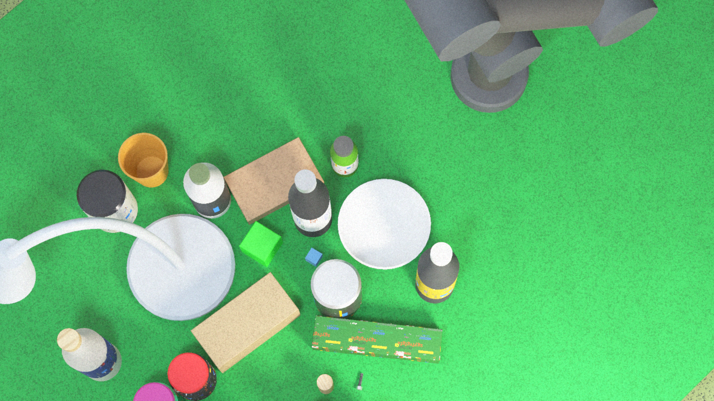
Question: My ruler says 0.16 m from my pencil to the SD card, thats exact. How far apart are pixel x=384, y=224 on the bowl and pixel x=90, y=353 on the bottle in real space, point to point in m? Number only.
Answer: 0.5

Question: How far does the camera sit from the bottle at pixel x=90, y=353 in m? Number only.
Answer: 1.88

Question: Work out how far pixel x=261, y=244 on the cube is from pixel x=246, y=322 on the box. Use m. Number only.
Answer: 0.12

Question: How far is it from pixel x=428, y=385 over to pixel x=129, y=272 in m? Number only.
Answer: 0.49

